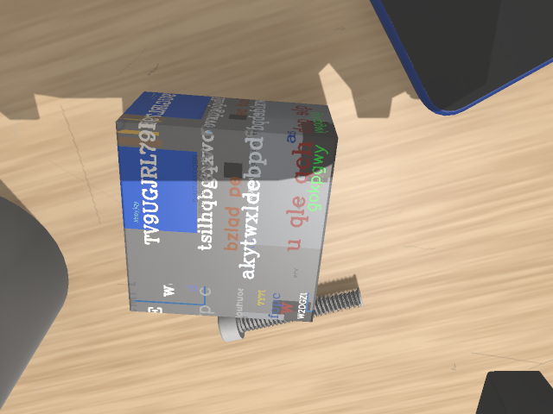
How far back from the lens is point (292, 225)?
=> 14 cm
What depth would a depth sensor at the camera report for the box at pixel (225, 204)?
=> 14 cm
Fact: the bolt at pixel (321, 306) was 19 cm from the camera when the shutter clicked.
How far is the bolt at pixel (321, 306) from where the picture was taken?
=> 19 cm
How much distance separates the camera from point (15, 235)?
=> 17 cm
